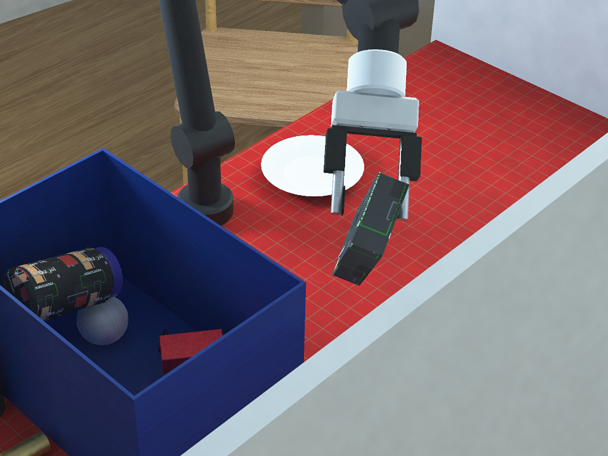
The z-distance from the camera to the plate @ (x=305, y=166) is 1.88 meters.
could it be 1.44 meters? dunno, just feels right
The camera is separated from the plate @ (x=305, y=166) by 1.88 meters.
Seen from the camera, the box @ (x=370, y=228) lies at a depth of 1.28 meters.
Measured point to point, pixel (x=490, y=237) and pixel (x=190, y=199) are 0.96 meters apart.
